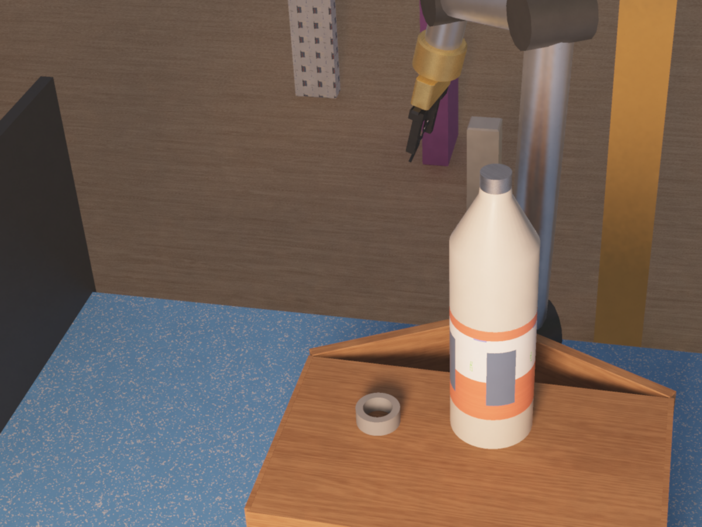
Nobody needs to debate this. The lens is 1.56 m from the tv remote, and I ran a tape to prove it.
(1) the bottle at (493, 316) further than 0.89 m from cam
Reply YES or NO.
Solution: YES
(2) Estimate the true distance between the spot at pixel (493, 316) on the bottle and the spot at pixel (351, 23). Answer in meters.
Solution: 3.99 m
